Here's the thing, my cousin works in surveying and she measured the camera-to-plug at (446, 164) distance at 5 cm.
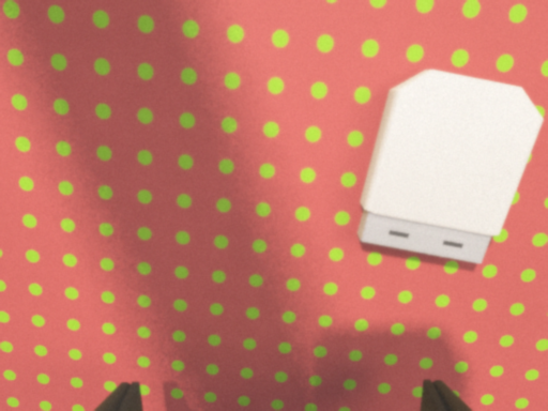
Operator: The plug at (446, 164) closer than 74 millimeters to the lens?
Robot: Yes.
